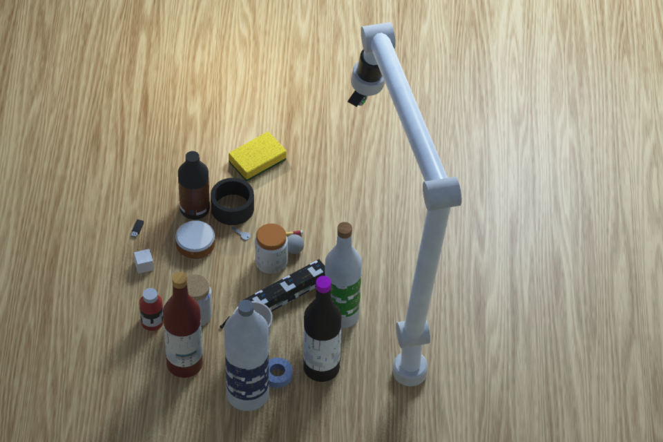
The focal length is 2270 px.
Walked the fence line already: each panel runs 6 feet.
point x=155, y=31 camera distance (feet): 17
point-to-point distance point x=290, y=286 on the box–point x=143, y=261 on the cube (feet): 1
